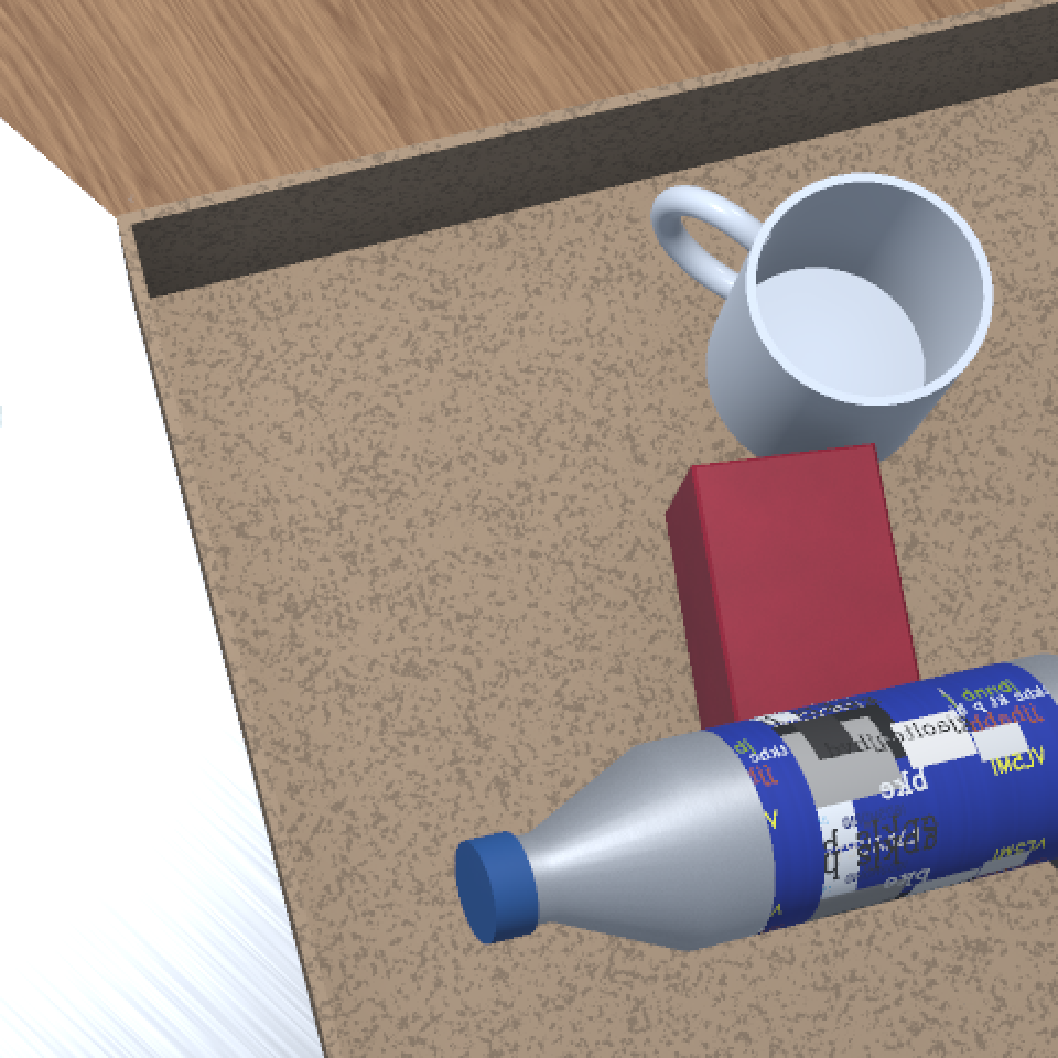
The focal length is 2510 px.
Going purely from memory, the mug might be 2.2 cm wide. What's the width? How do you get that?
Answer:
Depth ≈ 81.3 cm
Endpoints: (713, 328), (990, 309)
Apparent span = sqrt((990 - 713)^2 + (328 - 309)^2) = 278 px
Real span = depth * apparent span / focal length = 81.3 * 278 / 2510 = 9.0 cm
